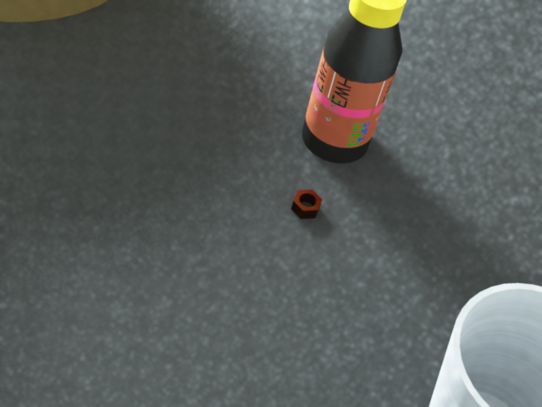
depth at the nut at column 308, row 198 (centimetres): 52.8
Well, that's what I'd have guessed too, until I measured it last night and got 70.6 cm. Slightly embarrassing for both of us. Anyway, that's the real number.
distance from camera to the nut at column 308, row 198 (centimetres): 70.6
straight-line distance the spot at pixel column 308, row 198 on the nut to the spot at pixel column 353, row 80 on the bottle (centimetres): 10.5
